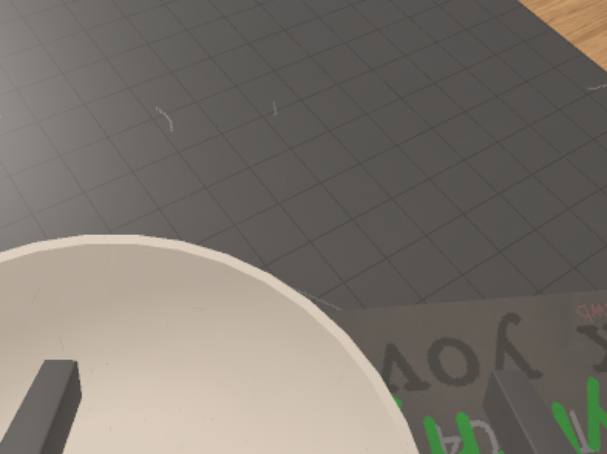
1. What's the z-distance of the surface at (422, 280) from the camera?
Close to 214 mm.
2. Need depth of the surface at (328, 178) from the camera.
232 mm.
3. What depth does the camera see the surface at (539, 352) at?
Depth: 204 mm.
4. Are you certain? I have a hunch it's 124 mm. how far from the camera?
I'd estimate 204 mm.
